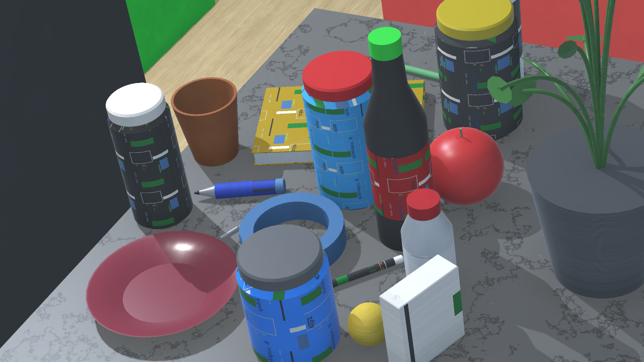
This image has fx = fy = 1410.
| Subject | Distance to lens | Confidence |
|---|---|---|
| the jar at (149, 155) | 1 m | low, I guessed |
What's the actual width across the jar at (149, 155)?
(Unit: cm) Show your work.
Depth ≈ 140.8 cm
Edge pixels: (118, 163), (179, 148)
Span in the image = √((179 − 118)² + (163 − 148)²) = 63 px
Physical span = depth × span in the image ÷ focal length = 140.8 × 63 ÷ 1410 = 6.3 cm
